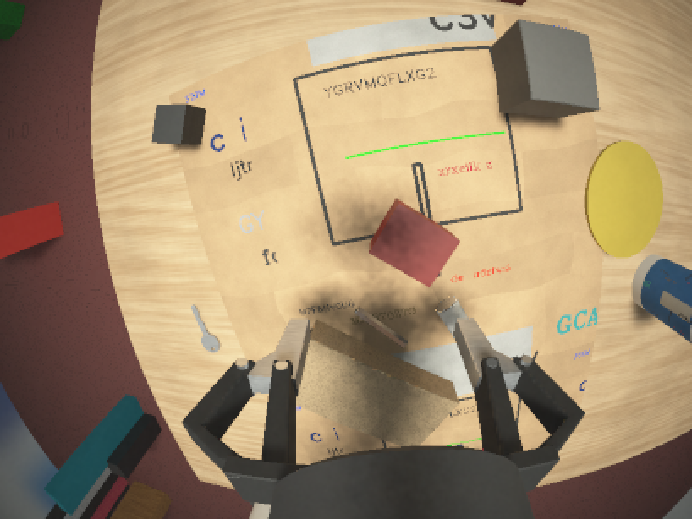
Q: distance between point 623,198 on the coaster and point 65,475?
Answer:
Around 191.2 cm.
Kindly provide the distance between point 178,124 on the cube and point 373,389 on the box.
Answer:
Around 24.7 cm.
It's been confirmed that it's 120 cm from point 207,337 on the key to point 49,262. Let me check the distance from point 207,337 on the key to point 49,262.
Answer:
120 cm.
